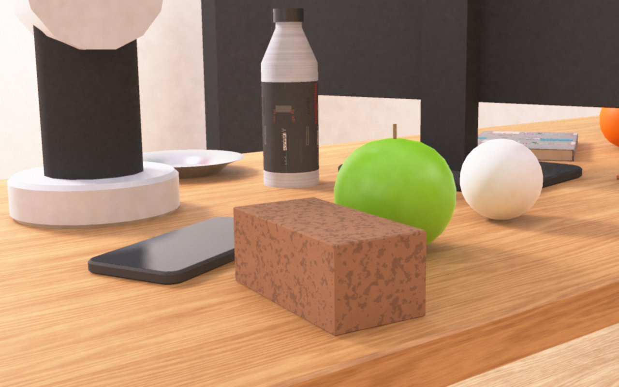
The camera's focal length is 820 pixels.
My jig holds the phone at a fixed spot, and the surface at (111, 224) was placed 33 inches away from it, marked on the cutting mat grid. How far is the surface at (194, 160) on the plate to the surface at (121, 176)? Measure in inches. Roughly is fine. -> about 15 inches
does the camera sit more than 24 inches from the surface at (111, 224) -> yes
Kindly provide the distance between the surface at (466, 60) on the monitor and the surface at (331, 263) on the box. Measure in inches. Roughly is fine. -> about 24 inches
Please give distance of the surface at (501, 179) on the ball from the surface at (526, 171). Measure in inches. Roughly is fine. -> about 1 inch
